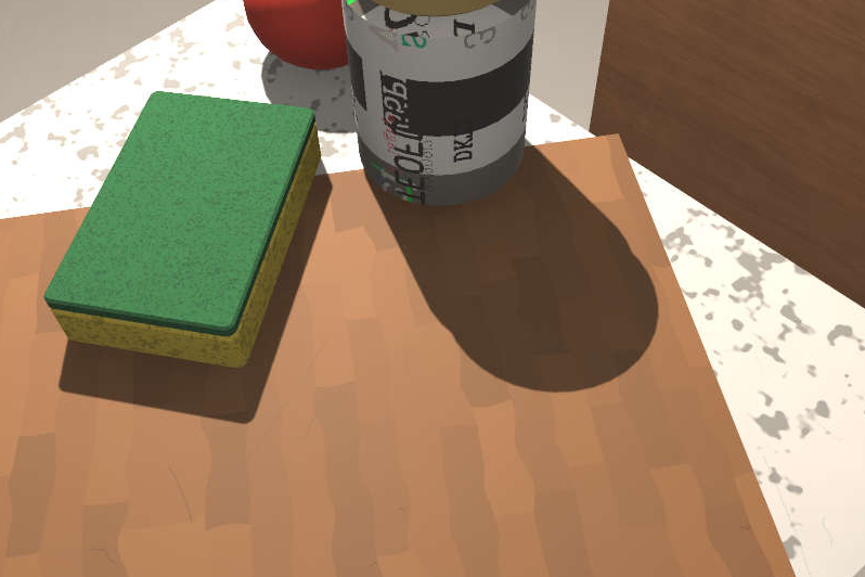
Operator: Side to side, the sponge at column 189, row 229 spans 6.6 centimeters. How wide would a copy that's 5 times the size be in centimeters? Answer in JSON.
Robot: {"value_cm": 33}
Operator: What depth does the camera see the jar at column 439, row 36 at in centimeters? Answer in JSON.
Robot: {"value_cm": 26.9}
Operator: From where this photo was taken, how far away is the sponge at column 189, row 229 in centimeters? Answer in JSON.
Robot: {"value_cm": 30.2}
